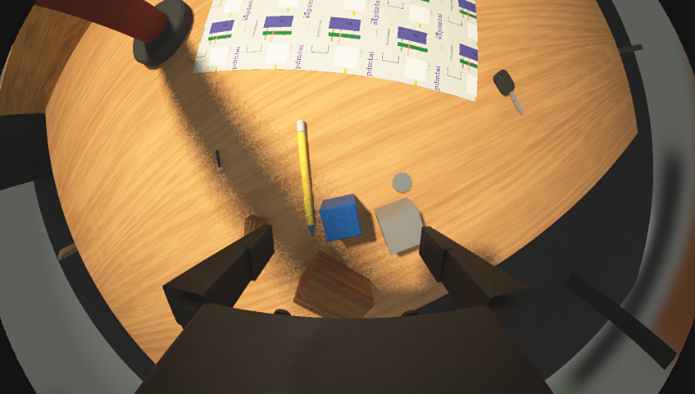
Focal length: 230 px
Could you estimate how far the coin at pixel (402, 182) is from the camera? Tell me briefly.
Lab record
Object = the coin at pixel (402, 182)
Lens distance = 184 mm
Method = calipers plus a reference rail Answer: 184 mm from the camera.
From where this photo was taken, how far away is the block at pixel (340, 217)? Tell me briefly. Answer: 156 mm.
